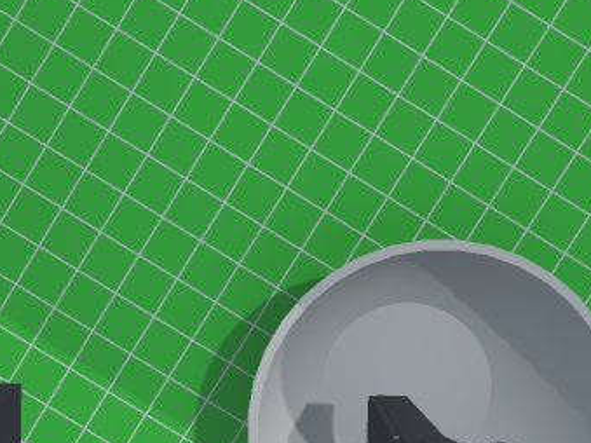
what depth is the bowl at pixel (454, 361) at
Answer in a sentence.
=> Measured from the camera, the bowl at pixel (454, 361) is 18.8 cm away.
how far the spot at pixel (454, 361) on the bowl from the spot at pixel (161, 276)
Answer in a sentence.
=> Between the spot at pixel (454, 361) on the bowl and the spot at pixel (161, 276), the distance is 10.6 cm.
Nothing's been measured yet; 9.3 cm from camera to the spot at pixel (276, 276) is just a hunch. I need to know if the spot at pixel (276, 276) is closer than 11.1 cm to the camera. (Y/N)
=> N
